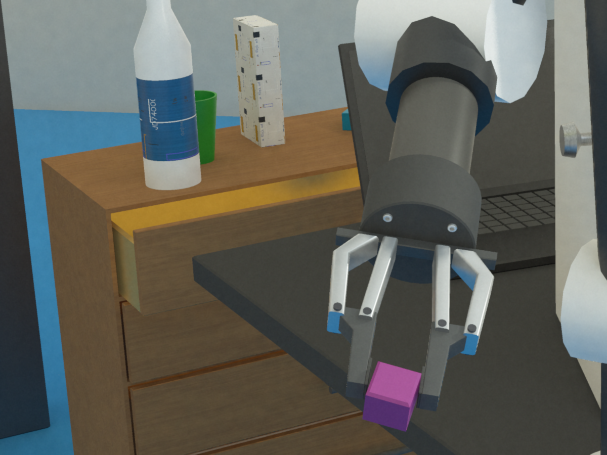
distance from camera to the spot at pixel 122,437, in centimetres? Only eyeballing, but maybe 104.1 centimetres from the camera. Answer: 214.6 centimeters or so.
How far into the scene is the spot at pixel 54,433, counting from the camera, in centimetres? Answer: Somewhere near 283.2 centimeters.
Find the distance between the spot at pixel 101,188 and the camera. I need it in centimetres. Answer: Roughly 211.2 centimeters from the viewpoint.
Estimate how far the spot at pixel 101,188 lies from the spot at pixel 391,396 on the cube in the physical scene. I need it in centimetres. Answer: About 141.1 centimeters, straight-line.
